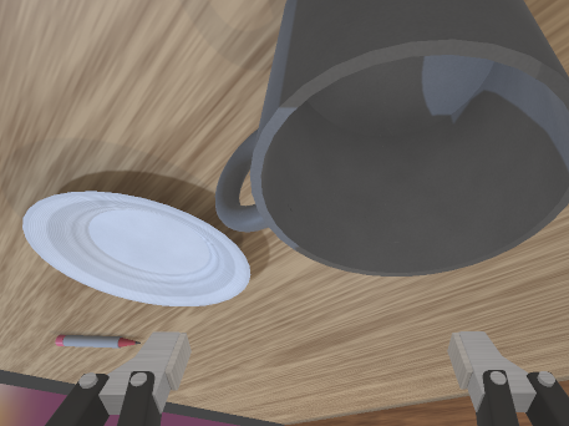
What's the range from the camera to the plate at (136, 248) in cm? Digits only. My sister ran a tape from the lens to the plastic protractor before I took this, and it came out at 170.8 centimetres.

29.3

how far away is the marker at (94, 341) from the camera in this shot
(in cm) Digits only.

45.5

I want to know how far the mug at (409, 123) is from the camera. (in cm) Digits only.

17.9

